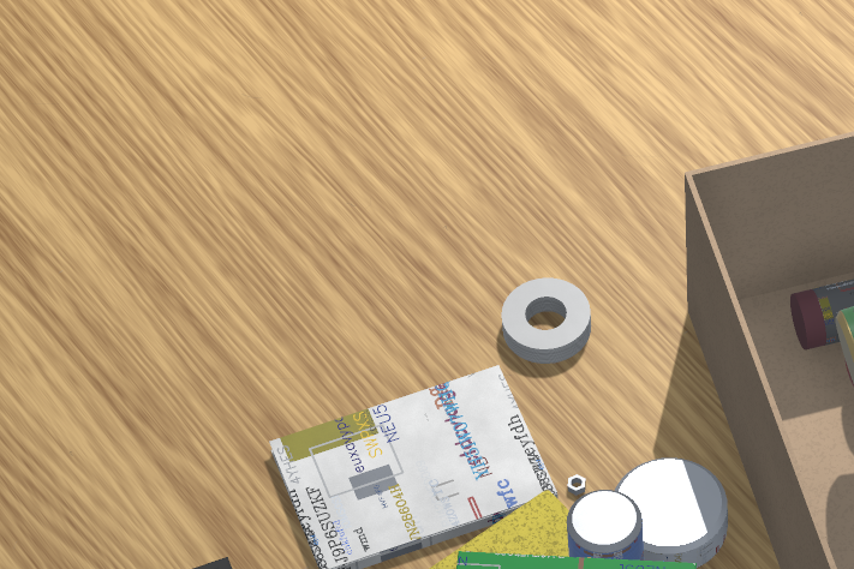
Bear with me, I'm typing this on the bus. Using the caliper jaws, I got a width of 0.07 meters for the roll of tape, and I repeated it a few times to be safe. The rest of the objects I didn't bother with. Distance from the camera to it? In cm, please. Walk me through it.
Real span = 7.0 cm, as given
Edges: (502, 320), (590, 320)
Span in the image = 590 − 502 = 88 px
Focal length ≈ 3640 px
Depth = focal length × real span / span in the image = 3640 × 7.0 / 88 = 289.5 cm
